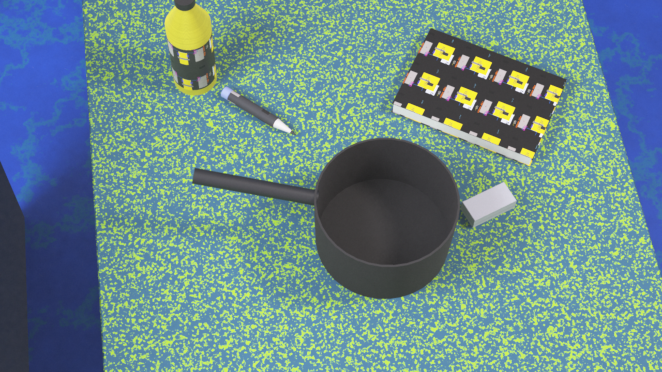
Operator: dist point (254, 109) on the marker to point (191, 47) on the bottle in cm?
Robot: 15 cm.
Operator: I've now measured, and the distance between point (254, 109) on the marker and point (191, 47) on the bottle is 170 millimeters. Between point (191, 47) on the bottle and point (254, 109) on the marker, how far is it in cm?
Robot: 17 cm.
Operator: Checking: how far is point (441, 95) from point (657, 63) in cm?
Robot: 129 cm.
